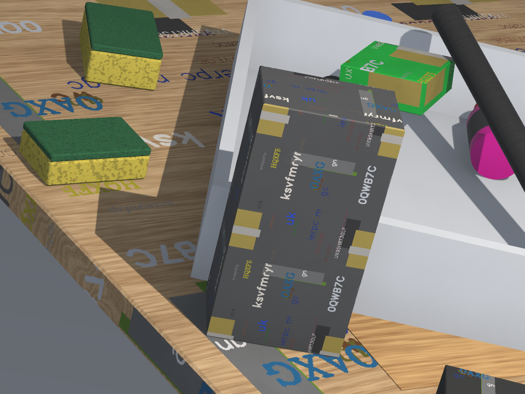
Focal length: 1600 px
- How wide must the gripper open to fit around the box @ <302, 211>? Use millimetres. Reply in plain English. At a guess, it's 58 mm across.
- 104 mm
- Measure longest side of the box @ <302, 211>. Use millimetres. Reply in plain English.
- It's 183 mm long.
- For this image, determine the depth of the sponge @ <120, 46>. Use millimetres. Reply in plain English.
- Looks like 1369 mm.
